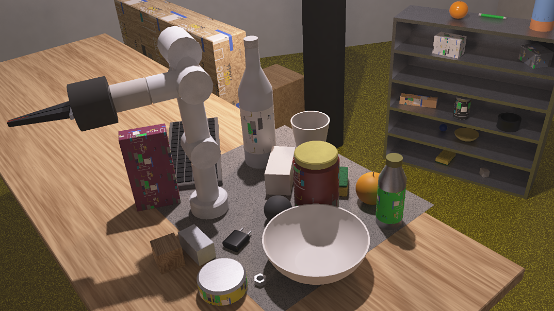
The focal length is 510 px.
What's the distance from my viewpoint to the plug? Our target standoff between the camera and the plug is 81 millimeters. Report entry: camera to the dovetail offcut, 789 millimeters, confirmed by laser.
964 millimeters.
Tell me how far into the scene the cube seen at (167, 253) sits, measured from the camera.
904 millimeters.
